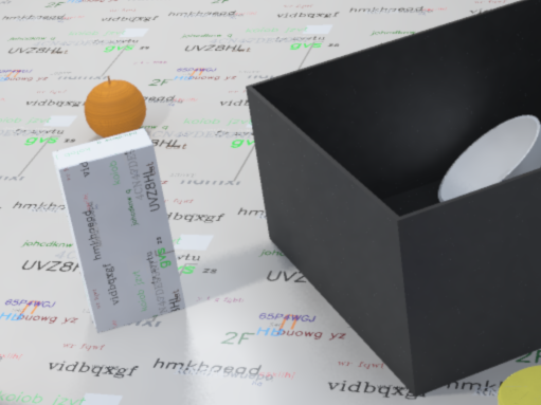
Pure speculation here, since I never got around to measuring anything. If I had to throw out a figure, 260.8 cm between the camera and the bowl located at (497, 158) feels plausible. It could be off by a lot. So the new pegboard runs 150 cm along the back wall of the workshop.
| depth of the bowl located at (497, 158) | 141.9 cm. |
